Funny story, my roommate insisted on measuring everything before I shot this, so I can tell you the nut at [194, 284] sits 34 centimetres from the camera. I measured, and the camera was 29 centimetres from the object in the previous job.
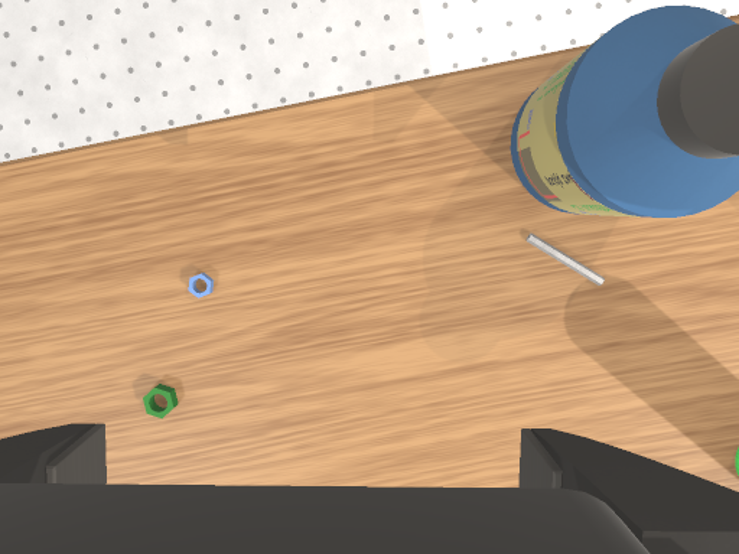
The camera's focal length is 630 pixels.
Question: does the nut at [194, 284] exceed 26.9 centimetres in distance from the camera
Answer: Yes.

